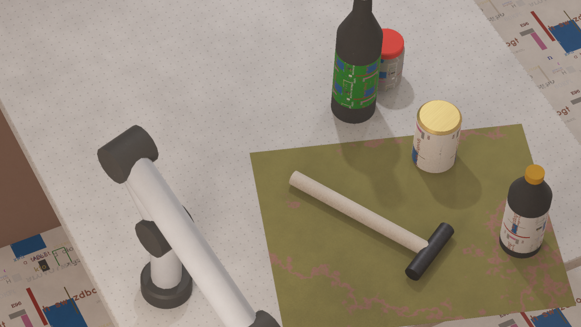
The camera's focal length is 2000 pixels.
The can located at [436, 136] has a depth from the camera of 325 cm.
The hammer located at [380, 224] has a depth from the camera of 323 cm.
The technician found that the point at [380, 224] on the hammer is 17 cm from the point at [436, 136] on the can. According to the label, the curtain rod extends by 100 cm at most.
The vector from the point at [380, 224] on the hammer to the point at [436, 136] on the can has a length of 17 cm.
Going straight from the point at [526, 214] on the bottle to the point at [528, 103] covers 35 cm.
